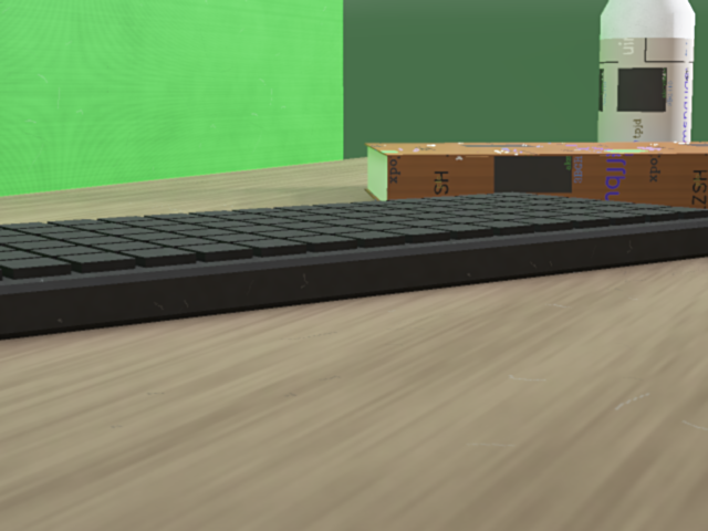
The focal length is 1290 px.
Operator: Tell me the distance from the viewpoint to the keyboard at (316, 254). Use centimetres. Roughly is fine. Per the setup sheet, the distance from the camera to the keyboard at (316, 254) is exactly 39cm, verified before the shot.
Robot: Seen from the camera, the keyboard at (316, 254) lies at a depth of 39cm.
